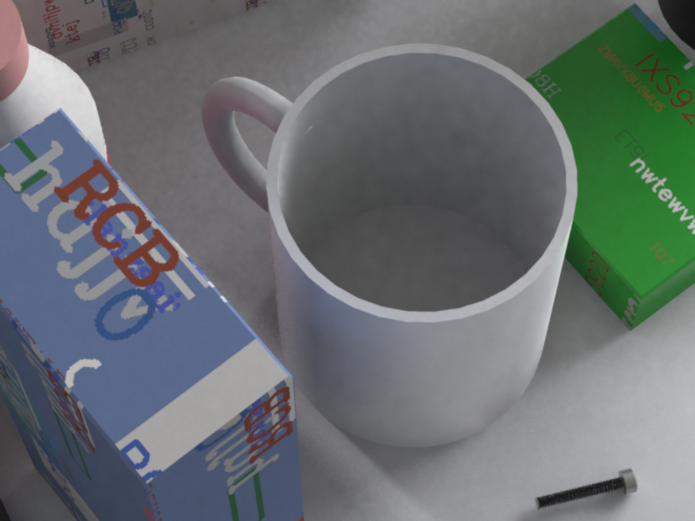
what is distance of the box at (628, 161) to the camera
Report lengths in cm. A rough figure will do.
65 centimeters
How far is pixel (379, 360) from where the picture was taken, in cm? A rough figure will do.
57 centimeters
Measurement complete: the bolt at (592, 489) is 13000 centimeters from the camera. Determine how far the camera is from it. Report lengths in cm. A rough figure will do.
I think there's been a mix-up: it looks like 62 centimeters, not 13000 centimeters.
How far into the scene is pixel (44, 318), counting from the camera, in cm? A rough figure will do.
45 centimeters
